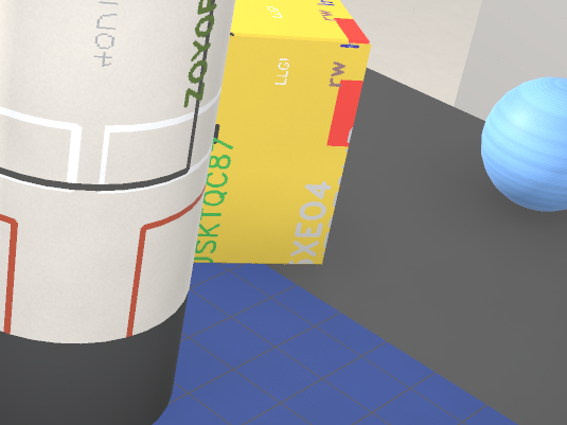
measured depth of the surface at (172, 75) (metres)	0.3
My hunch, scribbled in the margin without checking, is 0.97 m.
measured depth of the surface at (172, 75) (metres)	0.3
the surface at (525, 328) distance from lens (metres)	0.45
